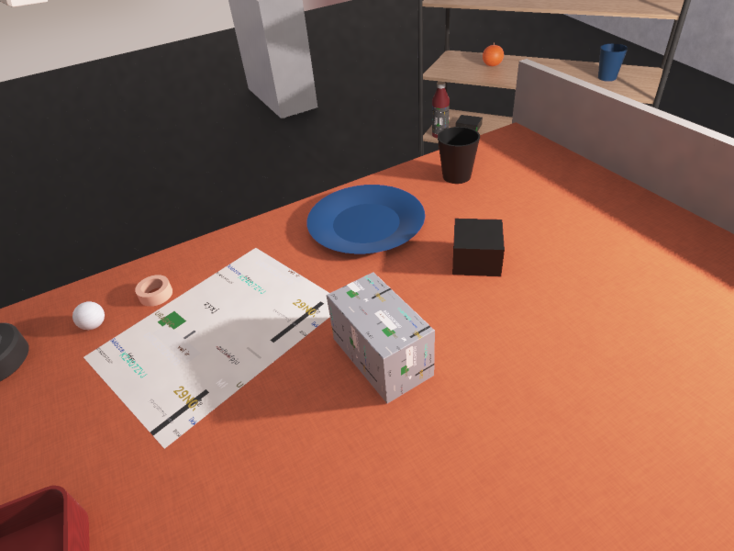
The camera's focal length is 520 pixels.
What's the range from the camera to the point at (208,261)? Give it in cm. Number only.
84.1

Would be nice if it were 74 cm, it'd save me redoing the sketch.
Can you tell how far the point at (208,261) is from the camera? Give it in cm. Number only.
84.1

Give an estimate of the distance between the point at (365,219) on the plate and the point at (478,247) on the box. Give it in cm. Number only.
22.9

